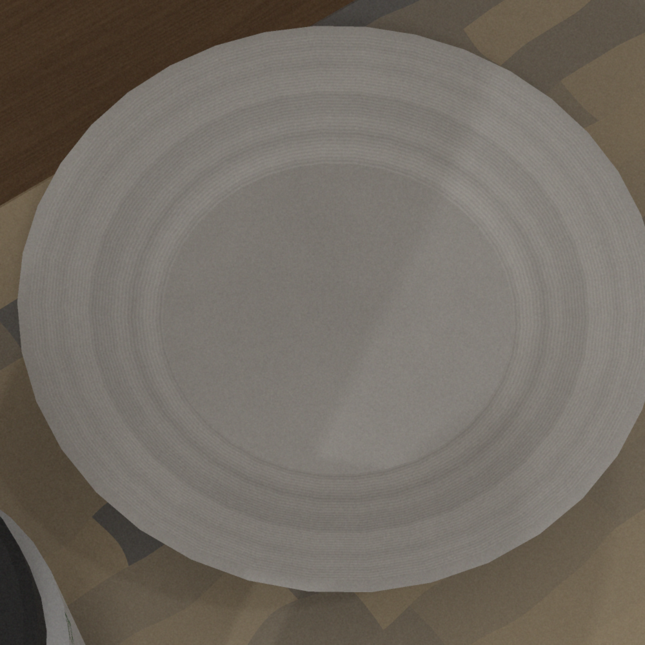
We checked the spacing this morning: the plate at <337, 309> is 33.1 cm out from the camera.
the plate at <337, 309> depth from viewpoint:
33.1 cm
